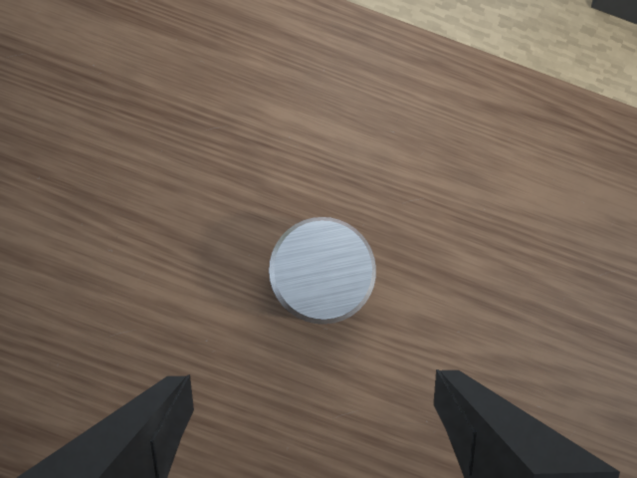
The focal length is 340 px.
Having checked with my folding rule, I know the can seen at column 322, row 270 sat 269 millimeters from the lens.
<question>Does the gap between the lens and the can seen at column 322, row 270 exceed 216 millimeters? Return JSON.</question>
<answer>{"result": true}</answer>
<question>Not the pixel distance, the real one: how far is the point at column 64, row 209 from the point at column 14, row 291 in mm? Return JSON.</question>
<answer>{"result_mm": 76}</answer>
